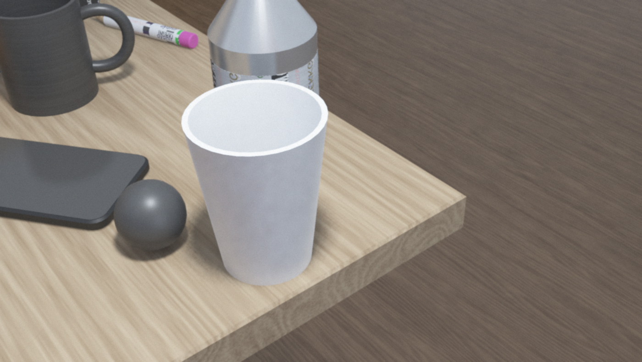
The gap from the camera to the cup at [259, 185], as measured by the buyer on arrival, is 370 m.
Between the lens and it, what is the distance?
Roughly 371 millimeters. The 370 m figure must have the wrong number or unit.
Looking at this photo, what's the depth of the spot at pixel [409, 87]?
2296 millimeters
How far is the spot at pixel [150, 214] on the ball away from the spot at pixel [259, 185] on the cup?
87 millimeters
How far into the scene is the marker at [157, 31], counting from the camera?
678 millimeters
